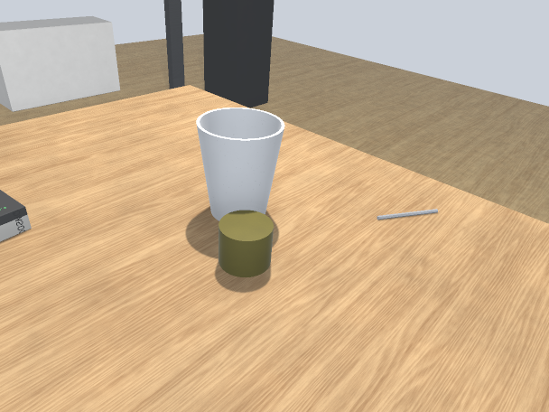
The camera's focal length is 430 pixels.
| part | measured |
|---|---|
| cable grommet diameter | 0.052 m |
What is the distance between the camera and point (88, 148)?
It's about 0.552 m away.

